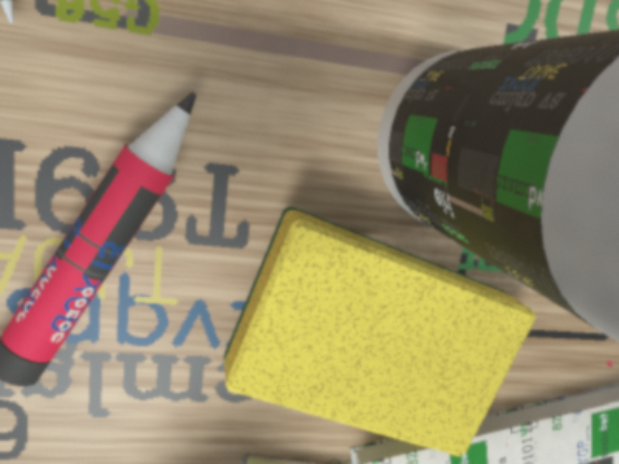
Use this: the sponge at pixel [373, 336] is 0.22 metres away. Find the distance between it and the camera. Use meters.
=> Using the given value, 0.22 metres.
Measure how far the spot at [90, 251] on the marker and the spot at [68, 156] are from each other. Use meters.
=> Straight line: 0.034 metres.
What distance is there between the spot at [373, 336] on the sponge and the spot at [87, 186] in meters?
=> It comes to 0.112 metres.
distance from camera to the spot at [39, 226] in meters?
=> Depth: 0.219 metres.
